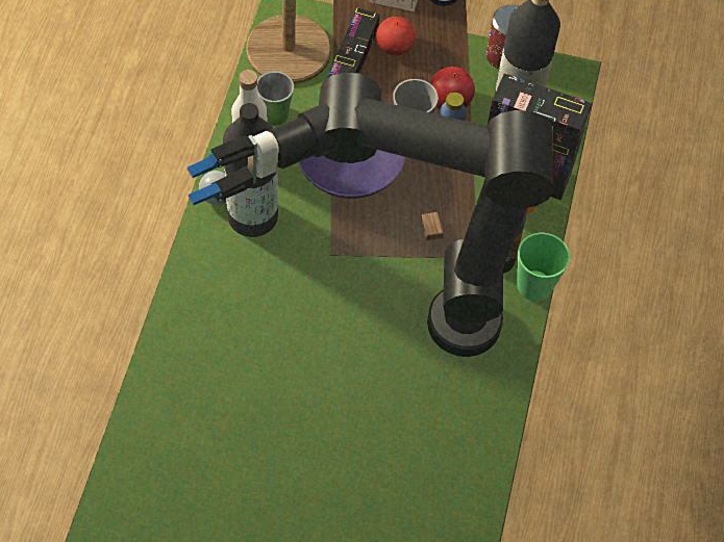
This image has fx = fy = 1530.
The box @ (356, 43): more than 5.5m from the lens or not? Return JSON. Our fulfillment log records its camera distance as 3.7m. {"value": false}
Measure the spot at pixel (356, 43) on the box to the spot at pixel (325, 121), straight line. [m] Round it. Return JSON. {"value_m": 0.7}
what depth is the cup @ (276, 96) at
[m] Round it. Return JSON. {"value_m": 3.6}
